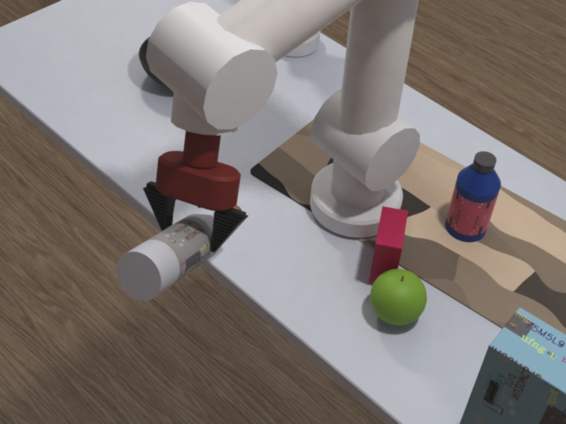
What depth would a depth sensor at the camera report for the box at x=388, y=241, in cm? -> It's roughly 114.5 cm from the lens.
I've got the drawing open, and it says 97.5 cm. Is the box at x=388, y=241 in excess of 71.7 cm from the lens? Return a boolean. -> True
